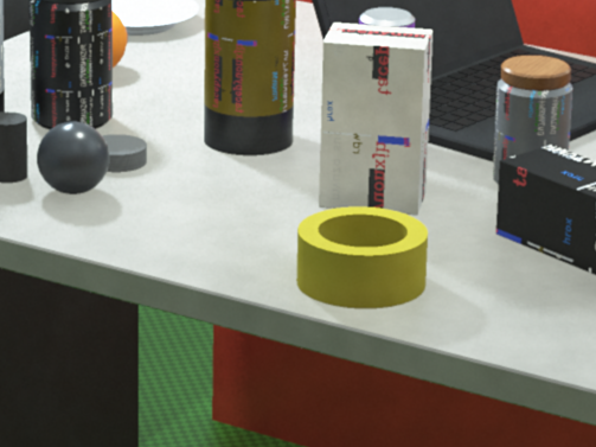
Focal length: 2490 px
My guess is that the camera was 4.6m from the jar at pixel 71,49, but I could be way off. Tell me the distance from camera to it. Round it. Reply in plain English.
The jar at pixel 71,49 sits 2.4m from the camera.
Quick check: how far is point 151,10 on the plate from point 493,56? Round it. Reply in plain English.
Going straight from point 151,10 on the plate to point 493,56 covers 0.4m.
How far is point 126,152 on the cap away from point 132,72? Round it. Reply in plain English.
Measured in 3D, the distance from point 126,152 on the cap to point 132,72 is 0.3m.
